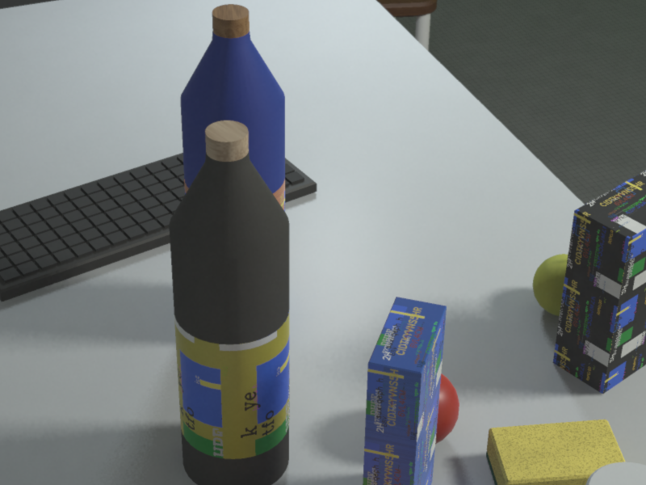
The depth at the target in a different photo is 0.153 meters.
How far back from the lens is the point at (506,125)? 3.341 meters
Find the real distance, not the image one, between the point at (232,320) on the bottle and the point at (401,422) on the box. 0.144 meters
